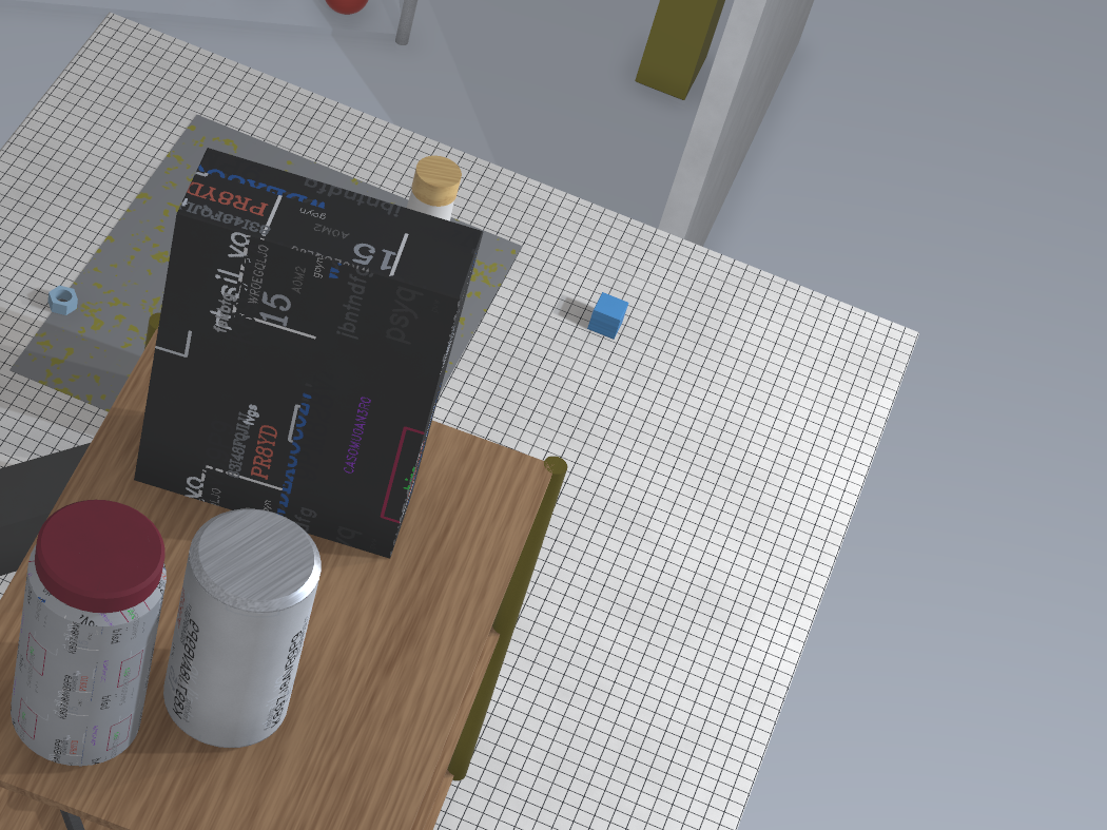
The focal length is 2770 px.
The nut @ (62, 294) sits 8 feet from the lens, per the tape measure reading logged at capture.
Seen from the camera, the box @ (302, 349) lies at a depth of 6 feet.
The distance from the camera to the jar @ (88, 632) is 5 feet.
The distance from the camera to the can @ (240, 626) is 5 feet.
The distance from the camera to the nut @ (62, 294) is 8 feet.
